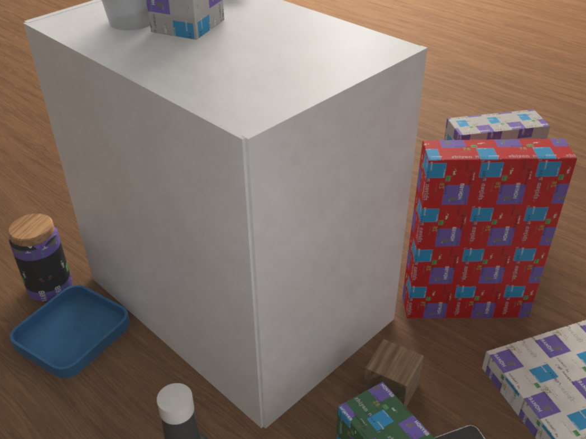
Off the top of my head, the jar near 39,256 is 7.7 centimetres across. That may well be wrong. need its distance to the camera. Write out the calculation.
Physical size ~ 7.0 cm
Edges: (17, 264), (62, 249)
Size in the image = sqrt((62 - 17)**2 + (264 - 249)**2) = 47 px
Focal length ~ 650 px
Depth = focal length * physical size / size in the image = 650 * 7.0 / 47 = 96.8 cm
